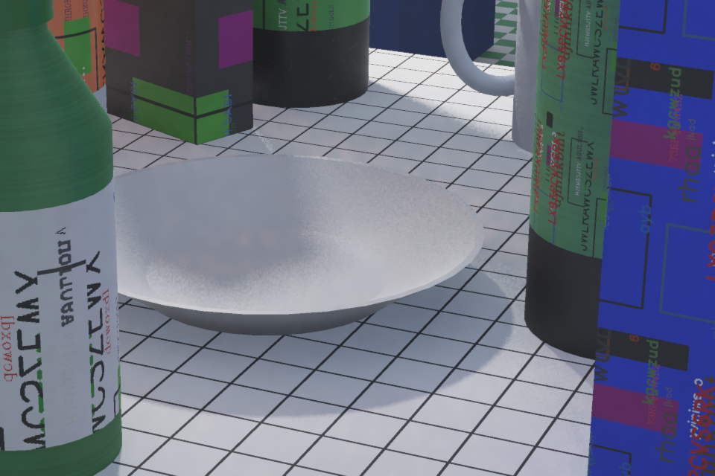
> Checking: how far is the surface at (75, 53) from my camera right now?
Estimated at 840 mm.
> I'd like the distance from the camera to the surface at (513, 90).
Somewhere near 922 mm.
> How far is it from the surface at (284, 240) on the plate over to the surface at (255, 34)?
I get 198 mm.
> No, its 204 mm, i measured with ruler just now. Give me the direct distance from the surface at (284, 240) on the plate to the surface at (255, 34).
It comes to 204 mm.
